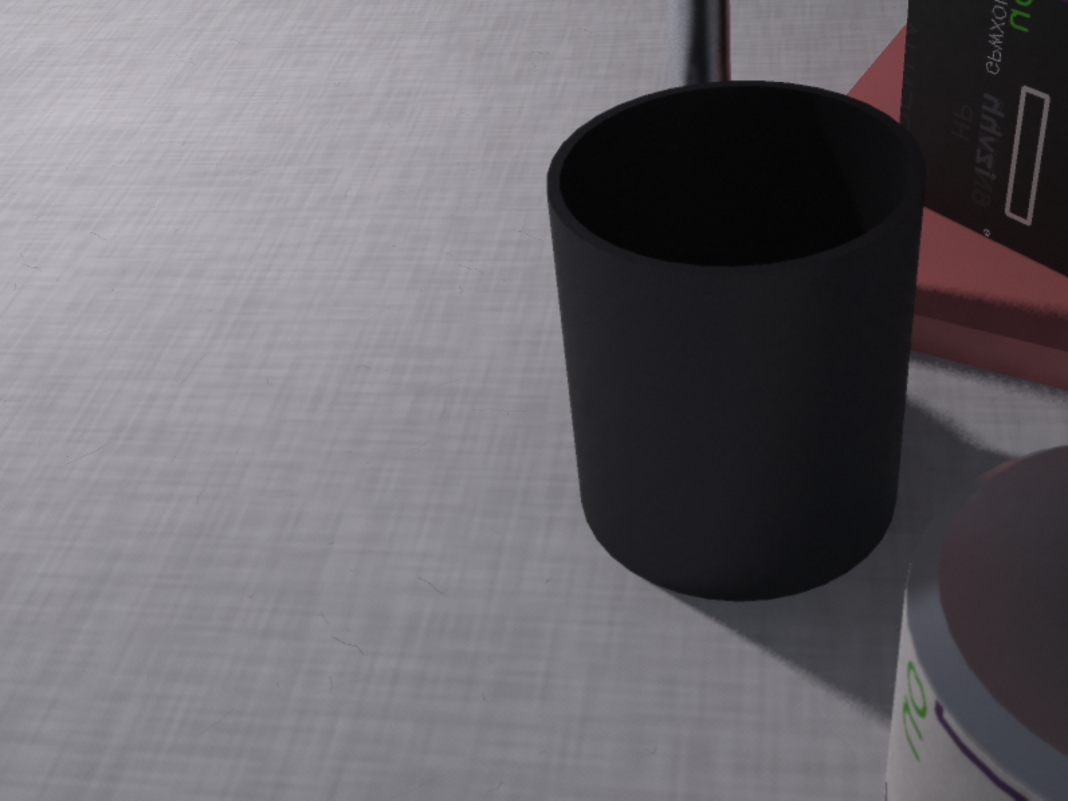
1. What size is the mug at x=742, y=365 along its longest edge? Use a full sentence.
The true length of the mug at x=742, y=365, not its pixel size, is 12.8 centimeters.
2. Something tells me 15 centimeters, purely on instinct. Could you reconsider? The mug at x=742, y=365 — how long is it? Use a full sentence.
Along its longest axis, the mug at x=742, y=365 measures 12.8 centimeters.
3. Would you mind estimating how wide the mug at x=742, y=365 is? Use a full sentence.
Measured across, the mug at x=742, y=365 comes to 7.9 centimeters.
